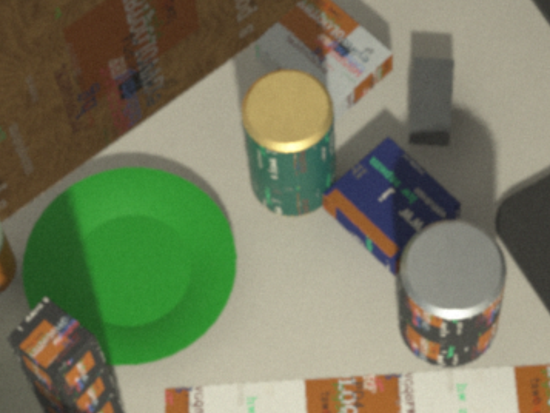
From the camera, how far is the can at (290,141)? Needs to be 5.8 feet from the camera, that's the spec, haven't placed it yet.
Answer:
That's 4.4 feet.
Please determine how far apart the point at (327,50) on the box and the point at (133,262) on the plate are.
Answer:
Around 0.7 feet, point to point.
